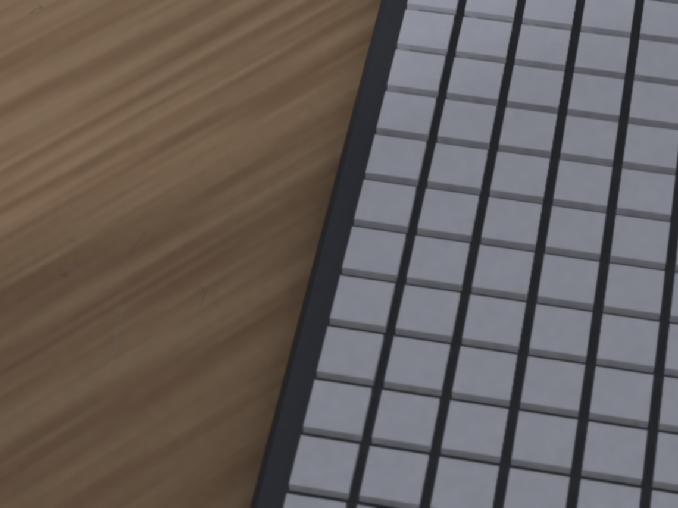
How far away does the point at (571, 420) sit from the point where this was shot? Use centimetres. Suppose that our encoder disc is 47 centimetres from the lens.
53.7 centimetres
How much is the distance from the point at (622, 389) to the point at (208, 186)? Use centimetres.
15 centimetres
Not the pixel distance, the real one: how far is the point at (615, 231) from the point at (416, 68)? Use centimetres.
8.8 centimetres
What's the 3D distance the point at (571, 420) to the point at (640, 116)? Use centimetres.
11.9 centimetres
